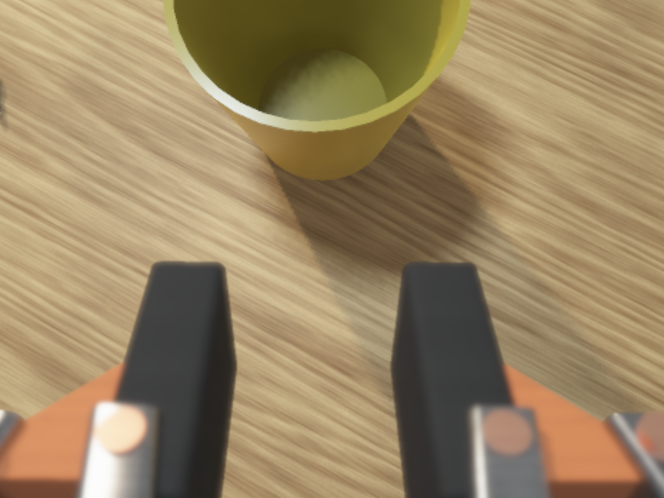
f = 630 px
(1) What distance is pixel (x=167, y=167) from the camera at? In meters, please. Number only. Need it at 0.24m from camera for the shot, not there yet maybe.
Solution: 0.273
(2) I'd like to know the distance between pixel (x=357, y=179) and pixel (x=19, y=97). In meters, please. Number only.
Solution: 0.157
